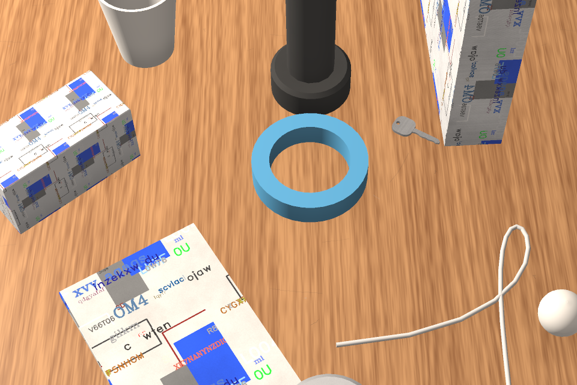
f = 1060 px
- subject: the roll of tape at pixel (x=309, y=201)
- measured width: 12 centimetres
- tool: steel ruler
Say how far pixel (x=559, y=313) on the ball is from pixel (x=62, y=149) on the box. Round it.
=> 50 centimetres
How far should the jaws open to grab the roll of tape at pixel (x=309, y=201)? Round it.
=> 12 centimetres
